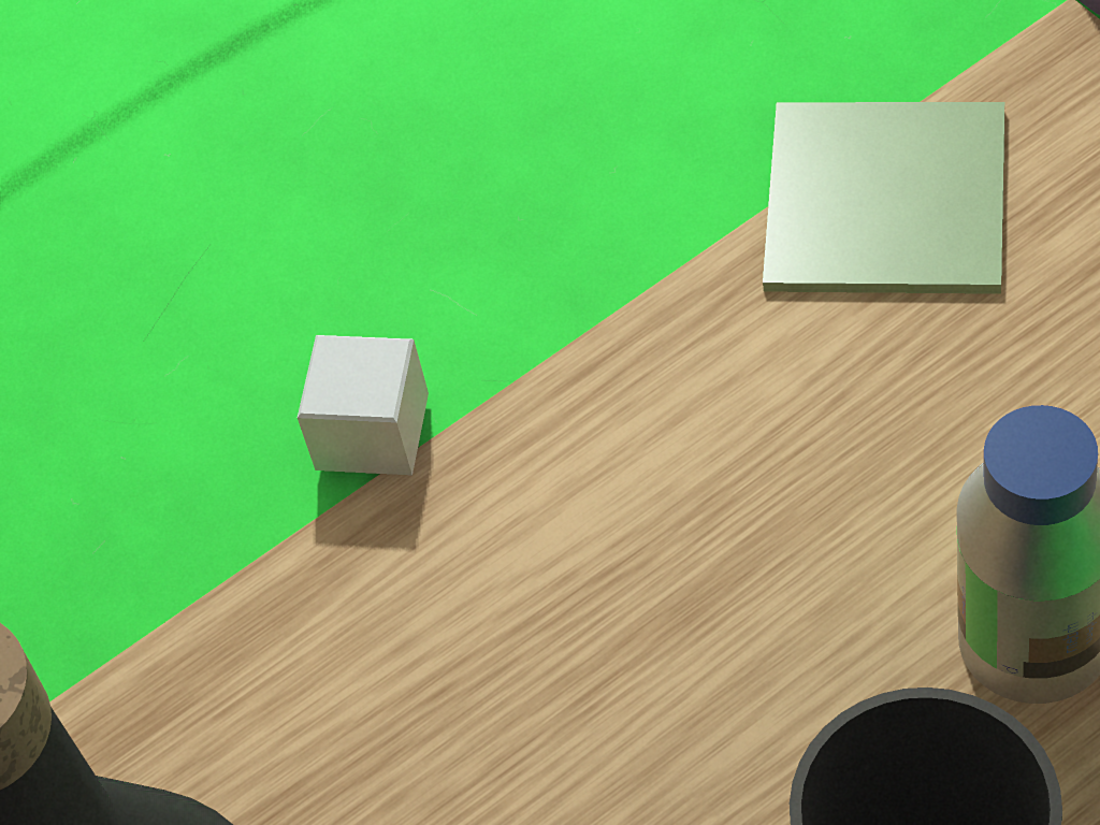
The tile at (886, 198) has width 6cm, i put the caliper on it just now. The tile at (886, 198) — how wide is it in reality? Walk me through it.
True span = 6.0 cm (given)
Answer: 6.0 cm
